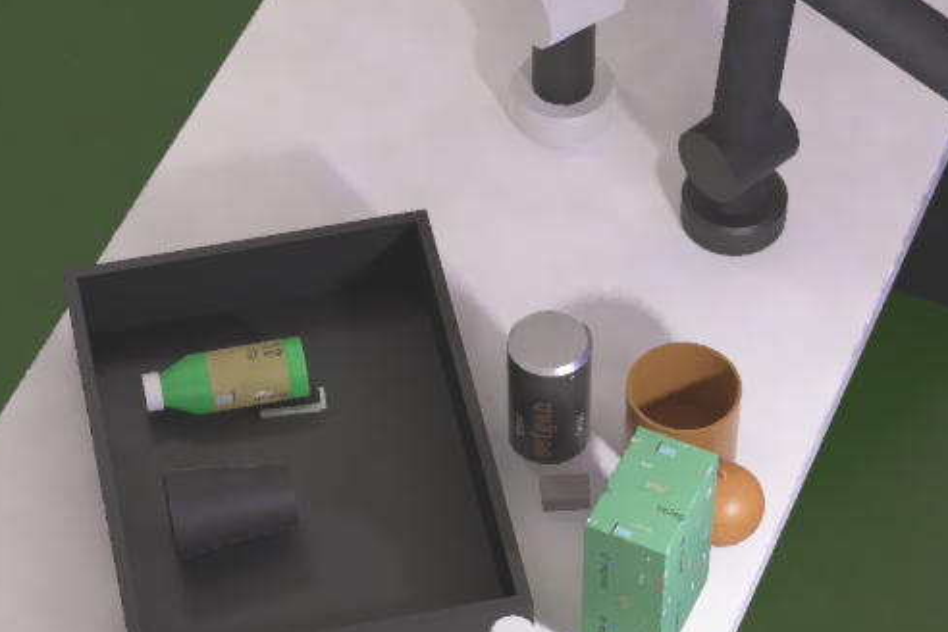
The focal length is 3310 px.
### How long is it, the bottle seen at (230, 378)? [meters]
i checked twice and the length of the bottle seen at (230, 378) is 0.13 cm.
It looks closer to 0.13 m, so I'd double-check that 0.13 cm.

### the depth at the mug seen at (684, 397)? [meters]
2.66 m

